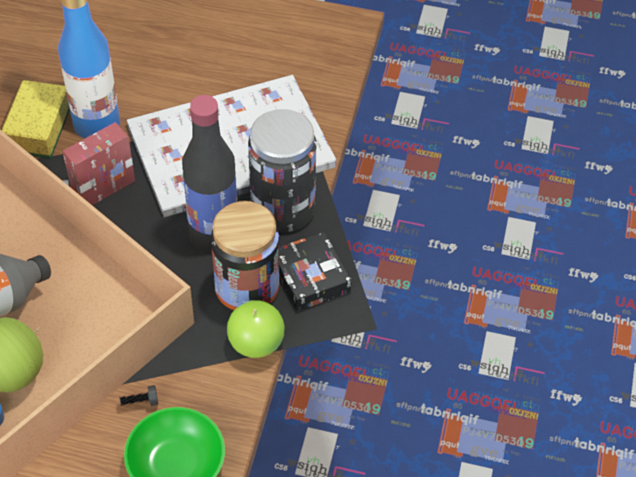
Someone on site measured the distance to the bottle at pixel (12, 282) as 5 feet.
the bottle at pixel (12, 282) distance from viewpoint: 5 feet
